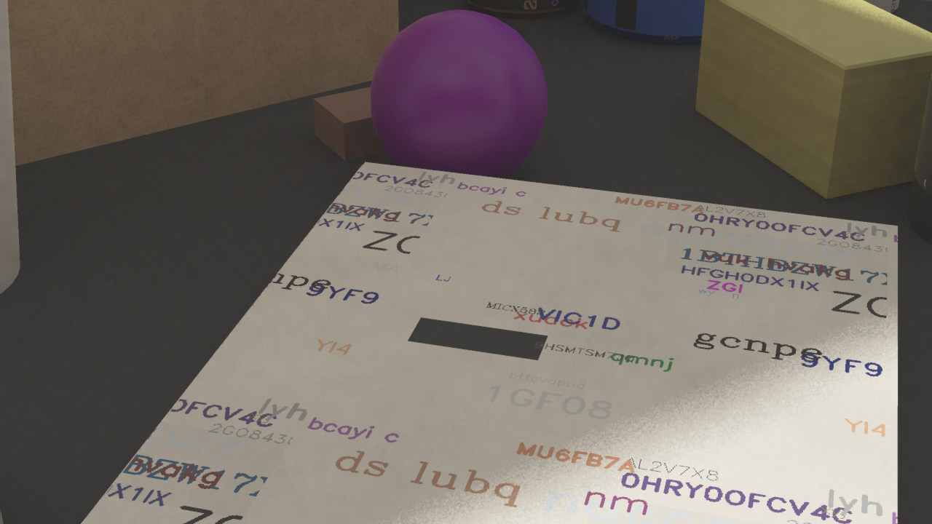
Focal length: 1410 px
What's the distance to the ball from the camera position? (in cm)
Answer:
42.5
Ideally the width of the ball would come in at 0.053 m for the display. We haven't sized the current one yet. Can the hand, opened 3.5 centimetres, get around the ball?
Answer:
nope
